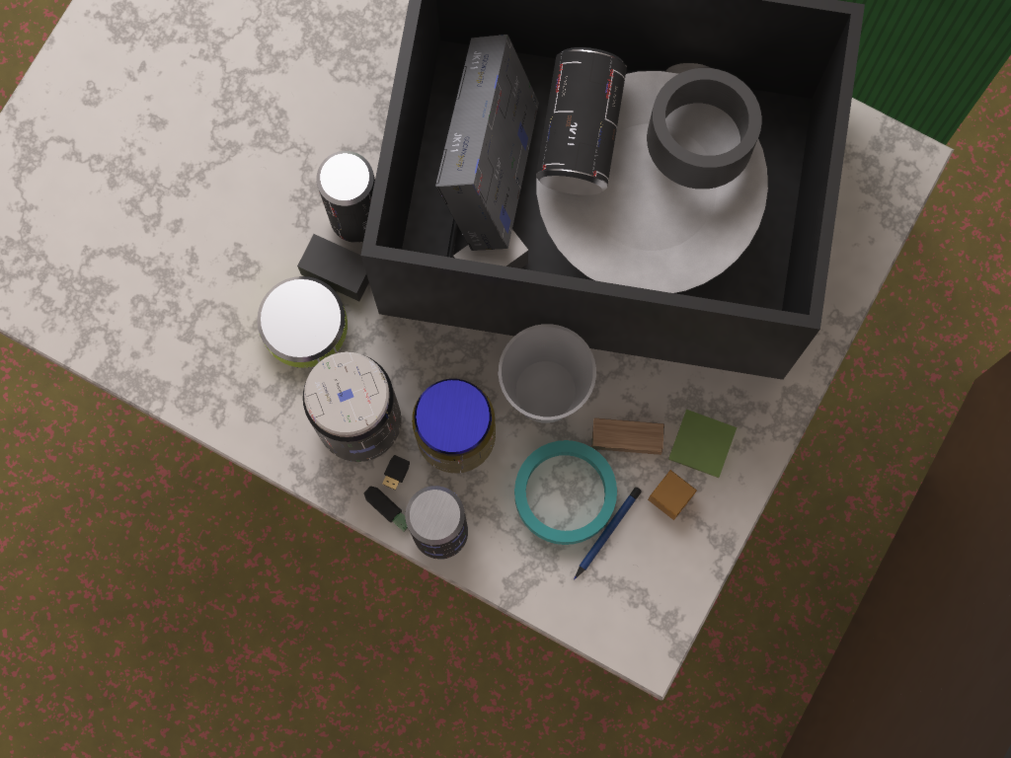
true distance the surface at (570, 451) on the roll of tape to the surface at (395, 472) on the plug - 0.17 m
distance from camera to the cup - 1.79 m
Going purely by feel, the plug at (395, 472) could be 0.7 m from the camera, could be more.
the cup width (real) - 0.09 m
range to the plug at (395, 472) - 1.76 m
